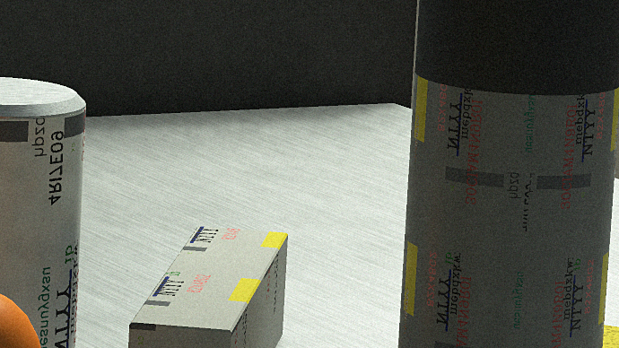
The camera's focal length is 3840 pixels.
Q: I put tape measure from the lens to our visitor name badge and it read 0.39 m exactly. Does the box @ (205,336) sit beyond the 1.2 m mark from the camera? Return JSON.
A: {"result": true}
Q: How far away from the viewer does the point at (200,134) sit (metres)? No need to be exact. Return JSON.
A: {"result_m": 2.1}
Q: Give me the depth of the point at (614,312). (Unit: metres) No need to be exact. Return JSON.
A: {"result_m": 1.7}
